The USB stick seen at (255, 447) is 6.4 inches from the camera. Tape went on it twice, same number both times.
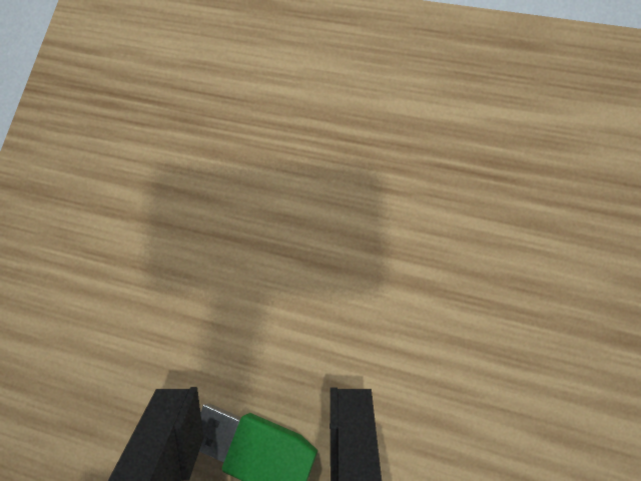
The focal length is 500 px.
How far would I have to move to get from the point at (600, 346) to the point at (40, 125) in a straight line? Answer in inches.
Approximately 9 inches
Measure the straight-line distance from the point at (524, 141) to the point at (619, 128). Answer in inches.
Approximately 1.3 inches
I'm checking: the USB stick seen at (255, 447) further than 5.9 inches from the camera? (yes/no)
Yes
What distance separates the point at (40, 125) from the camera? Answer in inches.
Approximately 8.3 inches
